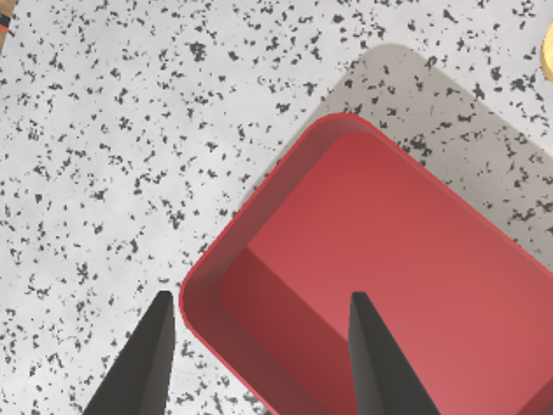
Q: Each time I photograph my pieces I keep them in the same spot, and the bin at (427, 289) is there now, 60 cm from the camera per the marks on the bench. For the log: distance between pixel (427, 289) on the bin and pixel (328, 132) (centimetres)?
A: 16.8 cm
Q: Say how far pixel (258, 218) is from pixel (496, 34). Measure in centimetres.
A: 26.8 cm
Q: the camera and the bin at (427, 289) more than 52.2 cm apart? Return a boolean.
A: True
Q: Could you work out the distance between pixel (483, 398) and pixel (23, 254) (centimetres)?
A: 49 cm
